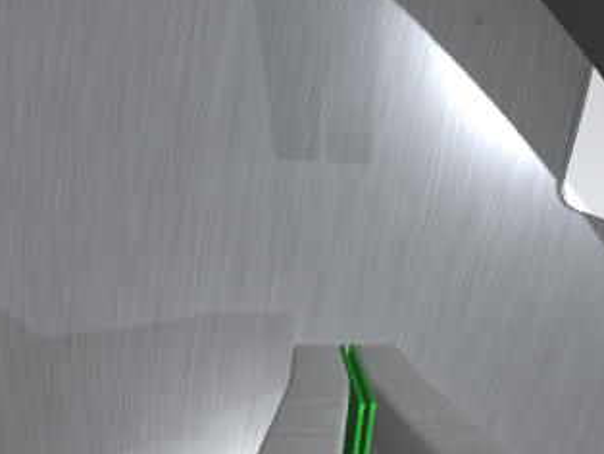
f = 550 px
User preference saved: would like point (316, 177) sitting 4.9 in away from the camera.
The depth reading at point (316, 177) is 5.4 in.
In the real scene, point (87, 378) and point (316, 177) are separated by 3.4 in, point to point.
